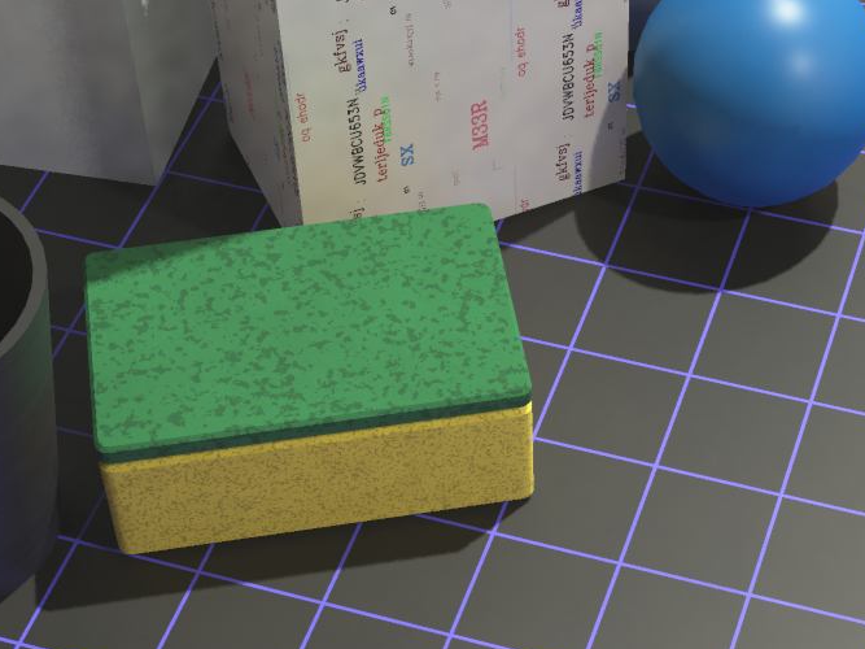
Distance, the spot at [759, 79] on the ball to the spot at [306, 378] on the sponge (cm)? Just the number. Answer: 14.2
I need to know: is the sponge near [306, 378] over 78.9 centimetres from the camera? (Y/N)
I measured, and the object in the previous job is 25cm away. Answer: N.
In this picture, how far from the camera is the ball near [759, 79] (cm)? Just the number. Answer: 59.1
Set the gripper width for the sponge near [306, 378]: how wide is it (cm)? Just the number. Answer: 10.1
